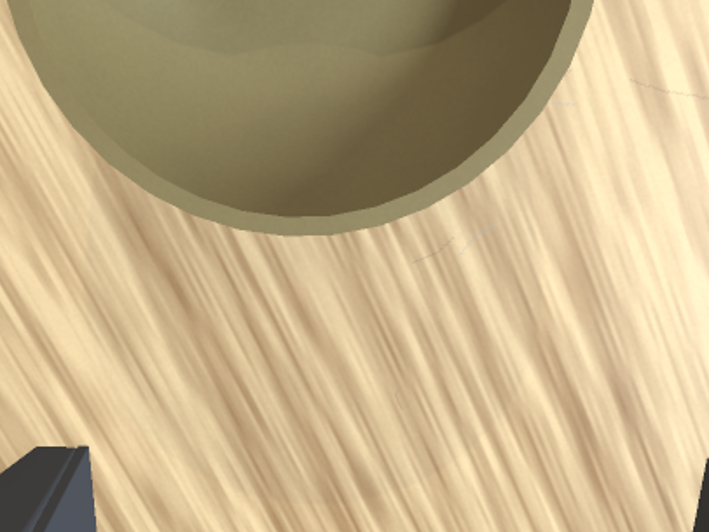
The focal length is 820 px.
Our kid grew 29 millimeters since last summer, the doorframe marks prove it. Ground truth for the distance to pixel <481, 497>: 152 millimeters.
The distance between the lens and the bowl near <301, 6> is 121 millimeters.
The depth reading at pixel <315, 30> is 122 millimeters.
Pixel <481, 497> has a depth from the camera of 152 millimeters.
